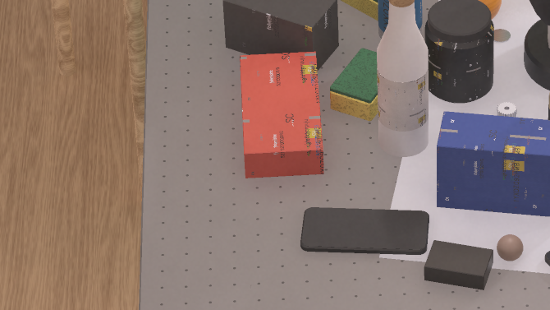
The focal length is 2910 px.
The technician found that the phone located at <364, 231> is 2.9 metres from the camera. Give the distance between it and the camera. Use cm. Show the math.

Distance from the camera = 290.0 cm (from the question)
There's nothing to calculate: the depth is 290.0 cm.
